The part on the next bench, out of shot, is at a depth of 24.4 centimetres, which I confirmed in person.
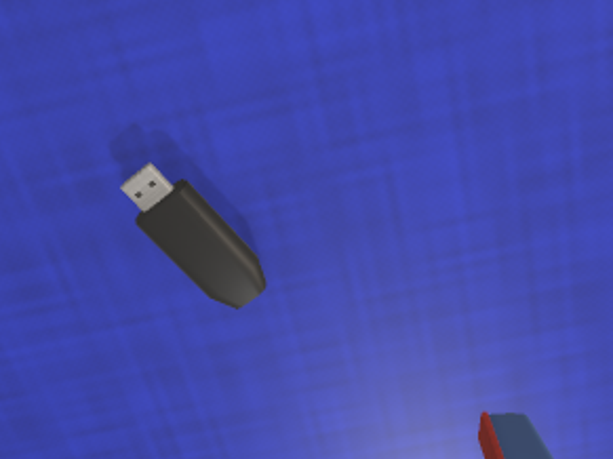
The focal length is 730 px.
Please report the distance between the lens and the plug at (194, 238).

About 14.6 centimetres.

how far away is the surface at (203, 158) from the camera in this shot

About 14.7 centimetres.

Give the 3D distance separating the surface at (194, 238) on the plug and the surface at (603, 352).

About 9.9 centimetres.

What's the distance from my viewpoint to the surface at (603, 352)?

About 17.1 centimetres.

